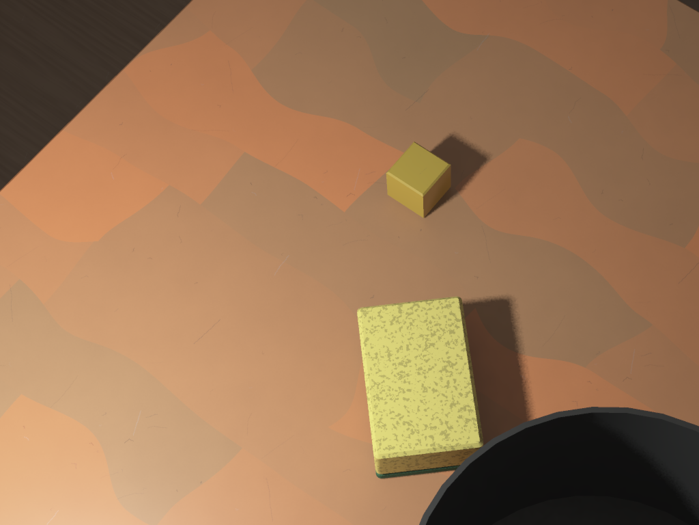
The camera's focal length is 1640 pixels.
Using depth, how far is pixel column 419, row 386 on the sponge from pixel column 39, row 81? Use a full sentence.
The straight-line distance between pixel column 419, row 386 on the sponge and pixel column 39, row 81 is 51.4 inches.
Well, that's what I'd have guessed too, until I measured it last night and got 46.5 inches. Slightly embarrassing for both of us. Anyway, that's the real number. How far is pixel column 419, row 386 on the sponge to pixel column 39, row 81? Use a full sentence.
Measured point to point, pixel column 419, row 386 on the sponge and pixel column 39, row 81 are 46.5 inches apart.
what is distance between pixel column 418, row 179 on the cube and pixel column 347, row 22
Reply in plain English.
Straight-line distance, pixel column 418, row 179 on the cube to pixel column 347, row 22: 5.2 inches.
